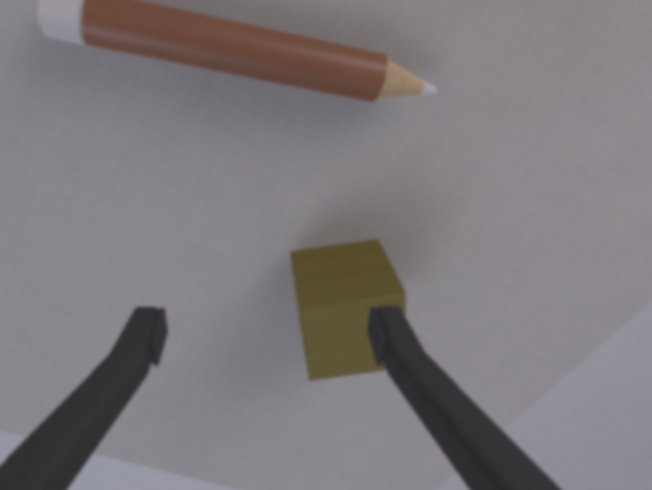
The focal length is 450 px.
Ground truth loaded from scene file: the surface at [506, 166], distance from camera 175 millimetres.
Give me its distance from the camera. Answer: 175 millimetres
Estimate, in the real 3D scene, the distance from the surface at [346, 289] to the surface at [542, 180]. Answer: ~89 millimetres
